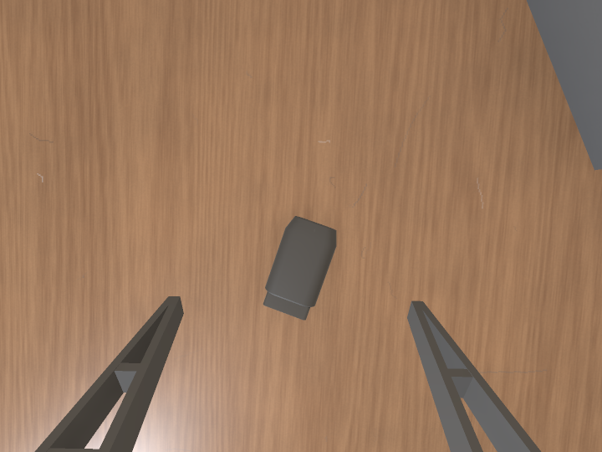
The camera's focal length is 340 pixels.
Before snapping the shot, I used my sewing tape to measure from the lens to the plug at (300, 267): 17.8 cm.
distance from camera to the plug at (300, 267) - 17.8 cm.
